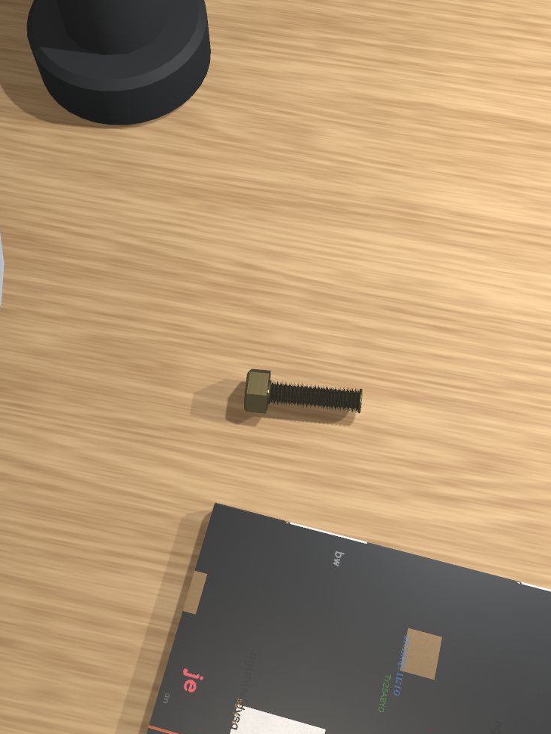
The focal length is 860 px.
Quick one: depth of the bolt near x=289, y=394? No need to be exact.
16 inches
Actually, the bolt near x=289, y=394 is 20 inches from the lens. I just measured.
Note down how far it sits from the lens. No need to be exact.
20 inches
